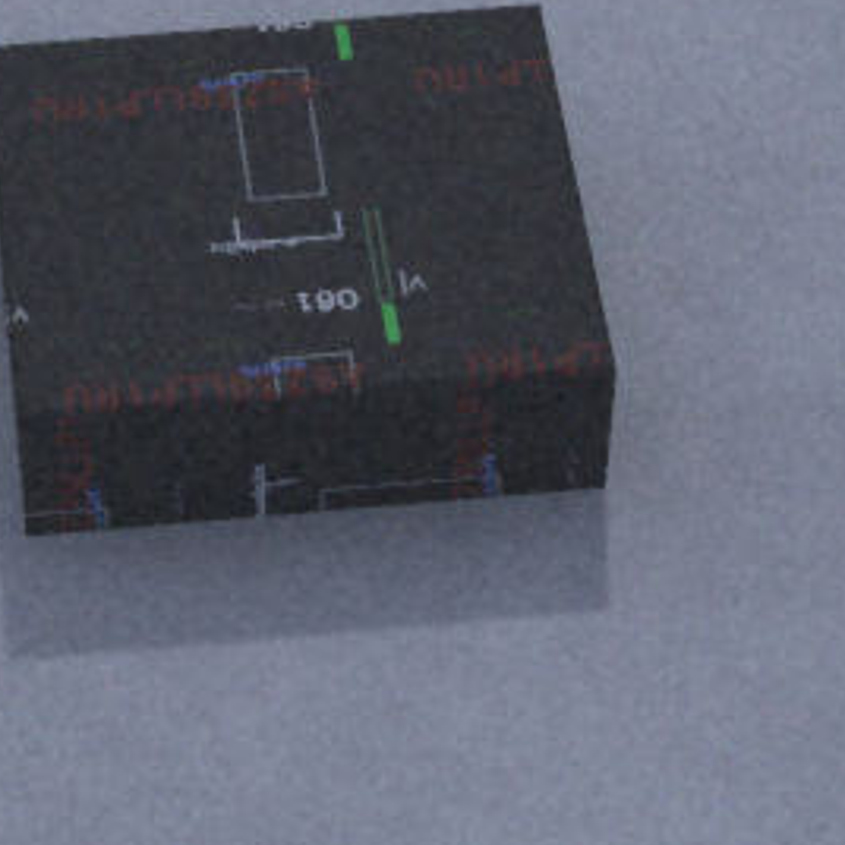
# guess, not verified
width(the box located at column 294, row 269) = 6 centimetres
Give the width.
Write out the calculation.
Depth: about 62.7 cm
Opposite edges: (4, 291), (589, 242)
Span in pixels = sqrt((589 - 4)^2 + (291 - 242)^2) = 587 px
Focal length: about 4340 px
Real span = depth * span in pixels / focal length = 62.7 * 587 / 4340 = 8.5 cm
